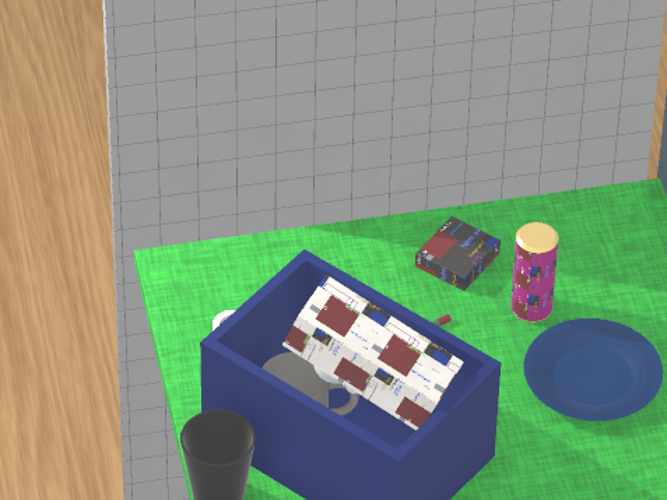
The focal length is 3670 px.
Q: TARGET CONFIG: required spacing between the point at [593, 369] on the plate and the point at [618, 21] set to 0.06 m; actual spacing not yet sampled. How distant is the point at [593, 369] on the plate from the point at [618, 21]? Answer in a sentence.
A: The distance is about 0.48 m.
